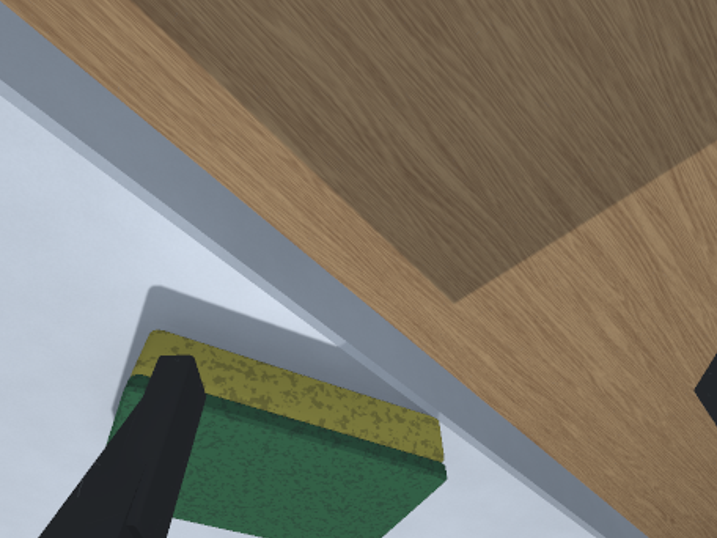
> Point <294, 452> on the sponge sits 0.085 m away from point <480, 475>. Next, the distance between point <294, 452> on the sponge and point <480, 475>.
It's 0.085 m.
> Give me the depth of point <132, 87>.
Depth: 0.858 m.
